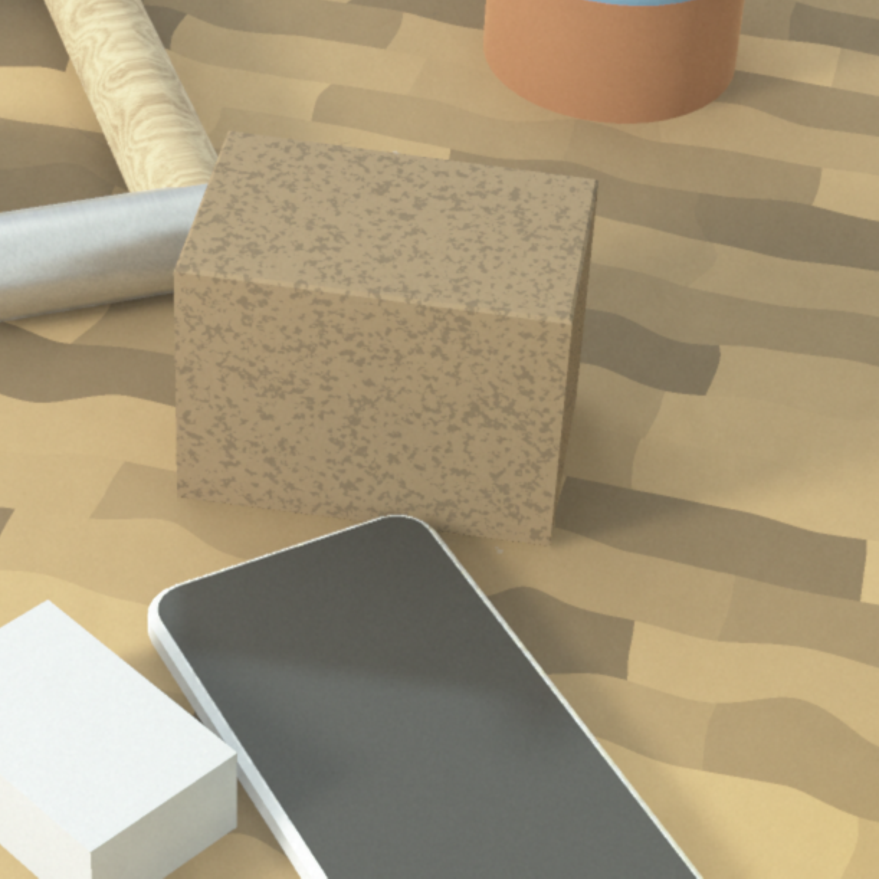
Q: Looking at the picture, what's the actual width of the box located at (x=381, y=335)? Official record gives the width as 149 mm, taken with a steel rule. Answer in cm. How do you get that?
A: True size = 14.9 cm, as given
So the width is 14.9 cm.
